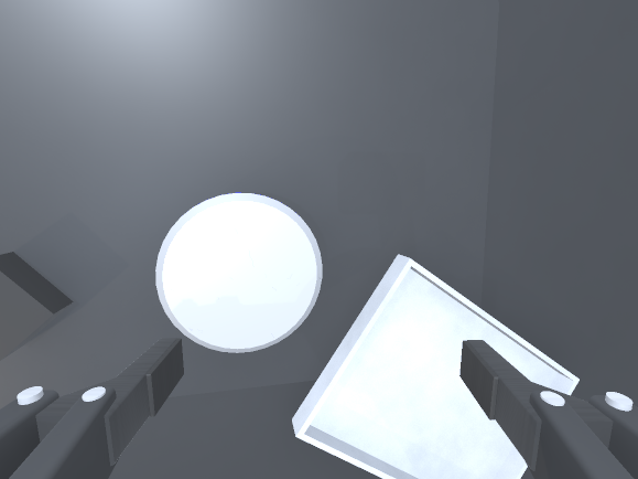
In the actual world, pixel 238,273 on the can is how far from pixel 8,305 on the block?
The segment joining pixel 238,273 on the can and pixel 8,305 on the block has a length of 11 cm.
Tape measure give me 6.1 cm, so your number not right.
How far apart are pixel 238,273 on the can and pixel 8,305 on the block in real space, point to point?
The straight-line distance between pixel 238,273 on the can and pixel 8,305 on the block is 6.1 cm.
